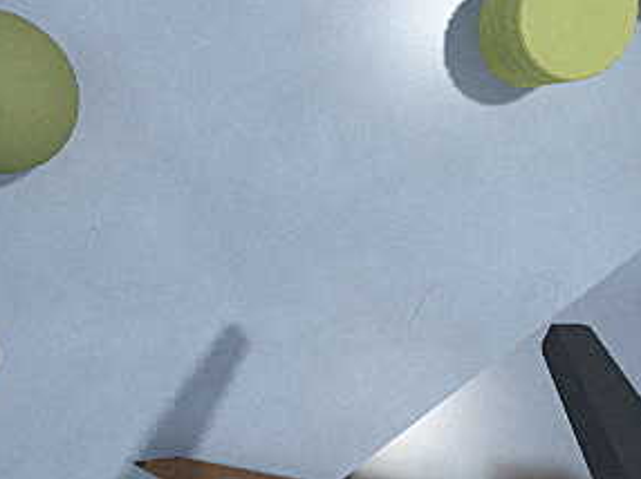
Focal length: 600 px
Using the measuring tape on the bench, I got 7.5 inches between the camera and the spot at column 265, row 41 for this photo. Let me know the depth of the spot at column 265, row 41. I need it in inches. 7.5
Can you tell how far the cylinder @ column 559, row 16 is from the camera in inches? 7.3
